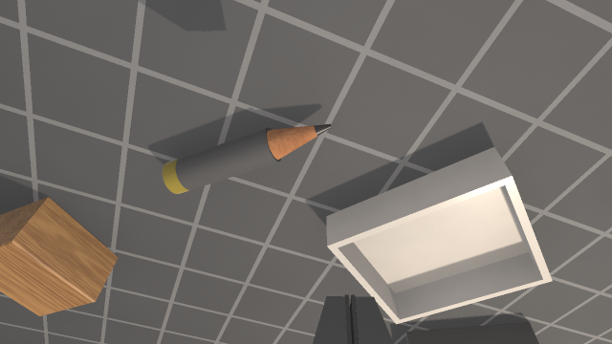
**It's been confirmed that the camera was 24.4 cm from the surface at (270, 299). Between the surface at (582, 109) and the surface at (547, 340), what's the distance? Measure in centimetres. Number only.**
19

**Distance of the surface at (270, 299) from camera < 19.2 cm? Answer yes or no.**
No.

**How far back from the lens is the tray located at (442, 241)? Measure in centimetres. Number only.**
20.1

